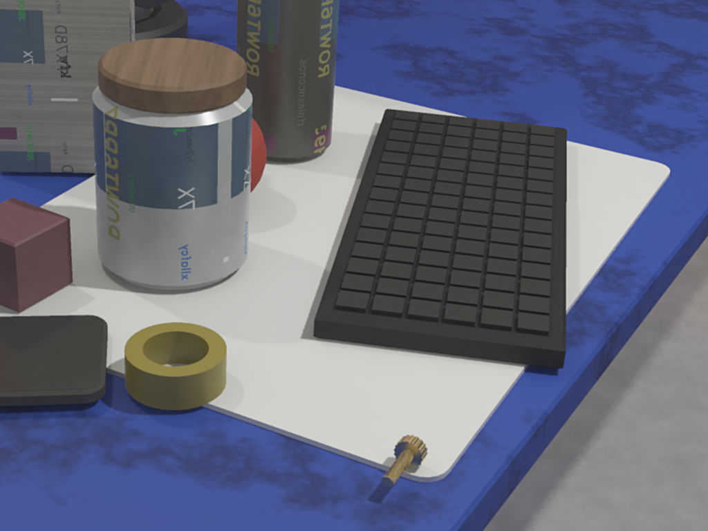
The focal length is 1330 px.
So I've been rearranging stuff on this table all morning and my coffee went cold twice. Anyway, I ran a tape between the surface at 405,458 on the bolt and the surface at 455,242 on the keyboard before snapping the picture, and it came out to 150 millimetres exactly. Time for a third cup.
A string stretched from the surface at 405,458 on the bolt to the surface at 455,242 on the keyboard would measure 150 millimetres.
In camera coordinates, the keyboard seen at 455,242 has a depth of 557 millimetres.
